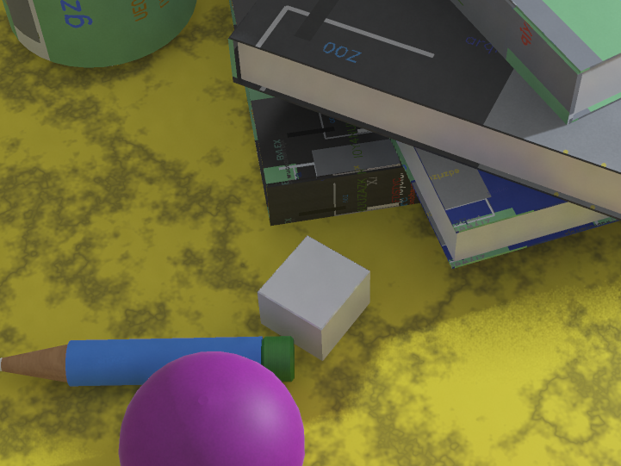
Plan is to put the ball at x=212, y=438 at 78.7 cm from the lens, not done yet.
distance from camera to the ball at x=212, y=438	33.9 cm
